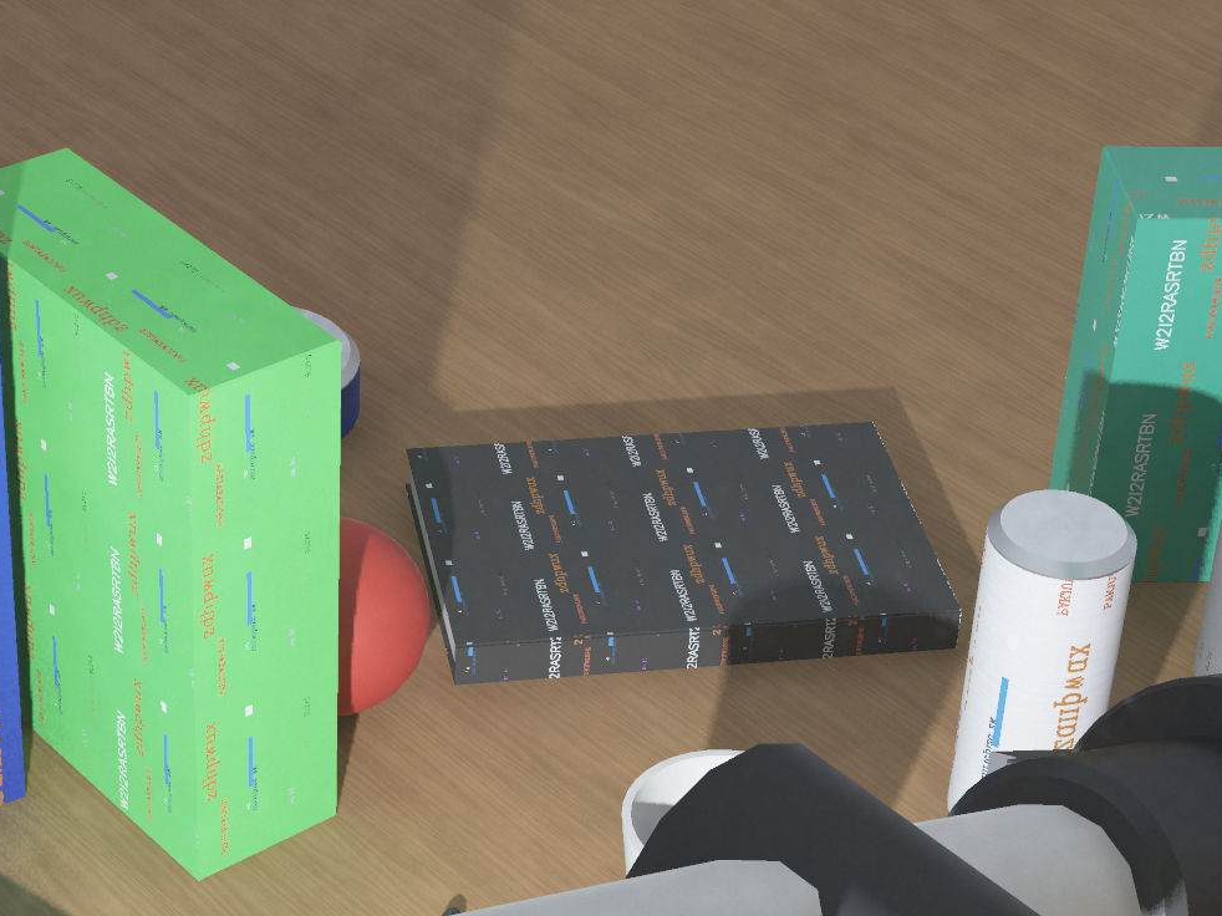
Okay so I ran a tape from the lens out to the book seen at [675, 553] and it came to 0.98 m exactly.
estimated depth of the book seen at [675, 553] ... 0.98 m
